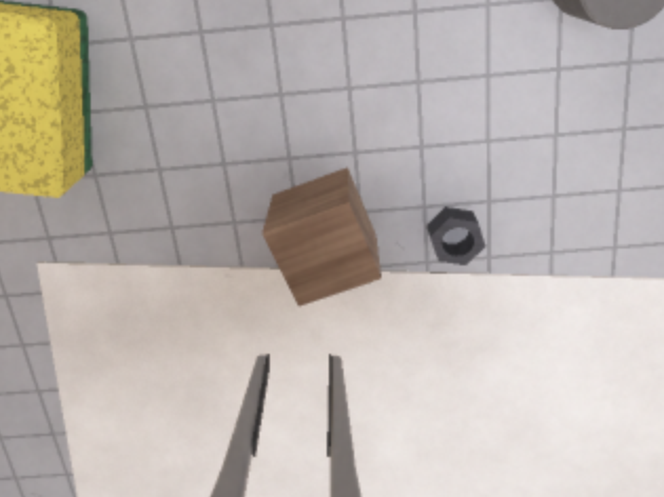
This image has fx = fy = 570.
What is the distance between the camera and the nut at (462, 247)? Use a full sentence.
Relative to the camera, the nut at (462, 247) sits at a depth of 0.231 m.
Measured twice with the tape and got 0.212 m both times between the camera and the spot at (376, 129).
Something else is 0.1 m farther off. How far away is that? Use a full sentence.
That comes to 0.312 m.
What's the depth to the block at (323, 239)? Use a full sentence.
Seen from the camera, the block at (323, 239) lies at a depth of 0.199 m.
